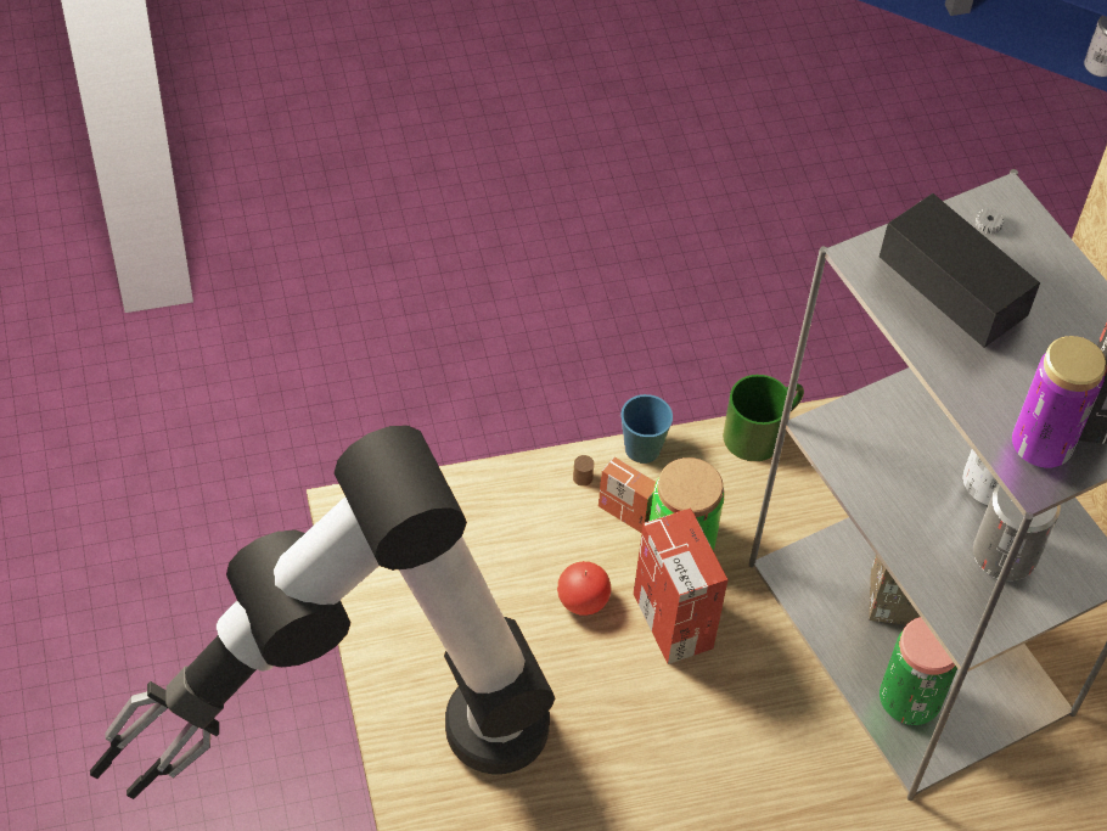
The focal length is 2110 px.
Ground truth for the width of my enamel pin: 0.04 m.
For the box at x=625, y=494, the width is 0.07 m.
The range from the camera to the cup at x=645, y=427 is 2.8 m.
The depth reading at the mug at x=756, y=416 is 2.84 m.
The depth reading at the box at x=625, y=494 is 2.68 m.
